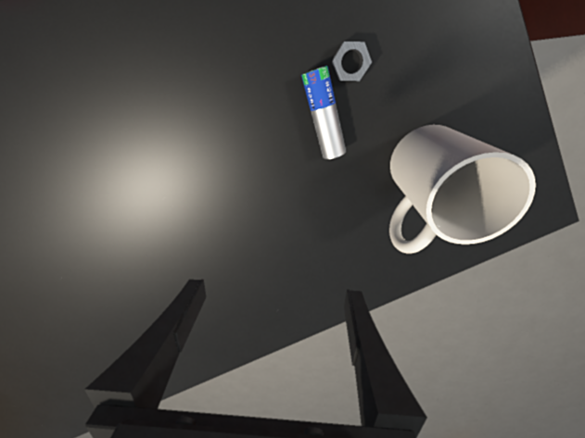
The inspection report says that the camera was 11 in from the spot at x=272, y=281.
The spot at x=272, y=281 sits 11 in from the camera.
